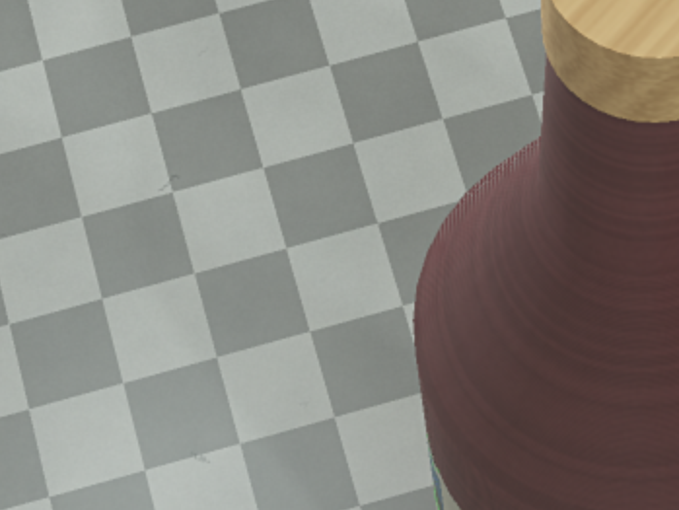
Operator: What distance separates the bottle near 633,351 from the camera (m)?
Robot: I'd estimate 0.378 meters.
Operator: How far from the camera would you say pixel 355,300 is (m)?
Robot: It's 0.631 meters away.
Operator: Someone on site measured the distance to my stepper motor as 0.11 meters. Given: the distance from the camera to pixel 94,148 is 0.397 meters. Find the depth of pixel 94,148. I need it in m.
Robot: That's 0.397 meters.
